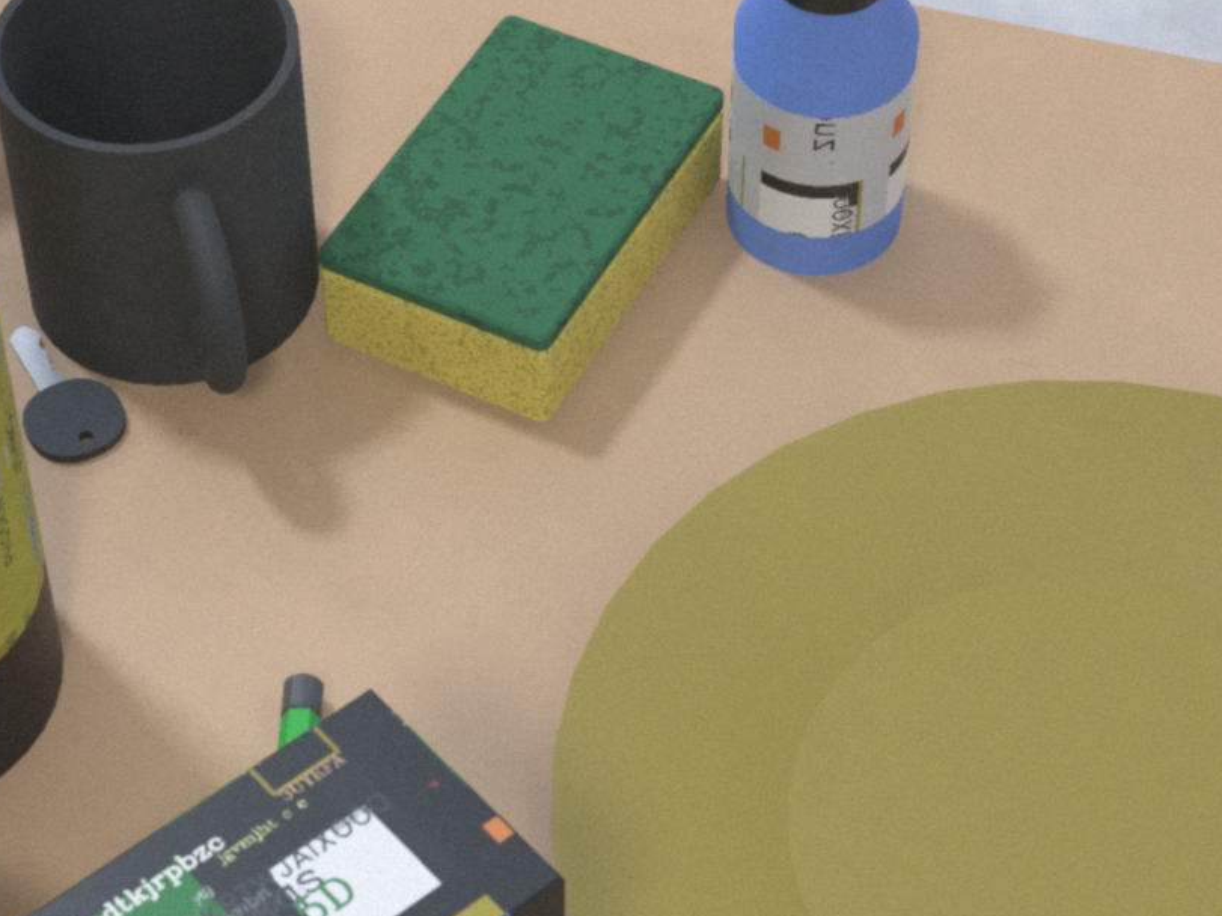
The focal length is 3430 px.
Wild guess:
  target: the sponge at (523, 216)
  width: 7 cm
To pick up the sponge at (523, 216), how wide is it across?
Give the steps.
Depth ≈ 91.5 cm
Opposite edges: (412, 133), (638, 294)
Apparent size = √((638 − 412)² + (294 − 133)²) = 277 px
True size = depth × apparent size ÷ focal length = 91.5 × 277 ÷ 3430 = 7.4 cm
